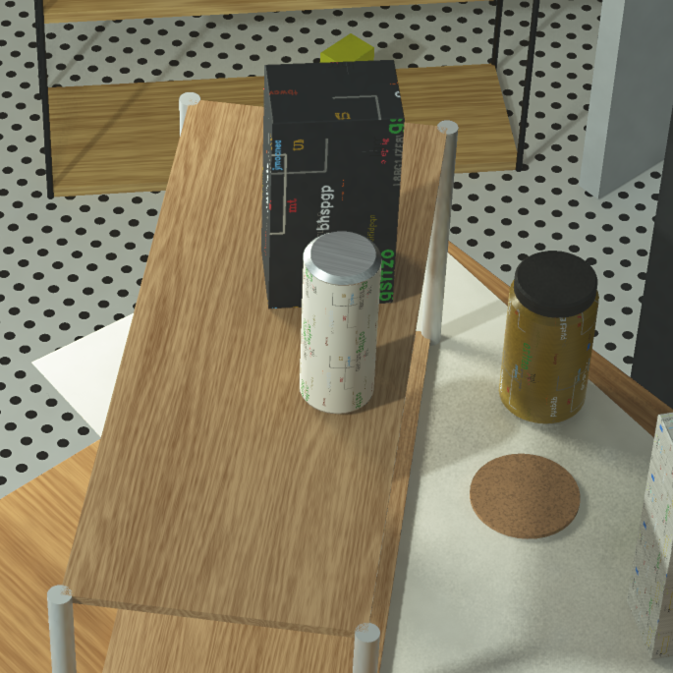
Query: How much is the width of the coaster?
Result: 0.3 feet
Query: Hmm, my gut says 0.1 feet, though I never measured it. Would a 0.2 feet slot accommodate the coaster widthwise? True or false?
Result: False
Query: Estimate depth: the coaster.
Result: 7.2 feet
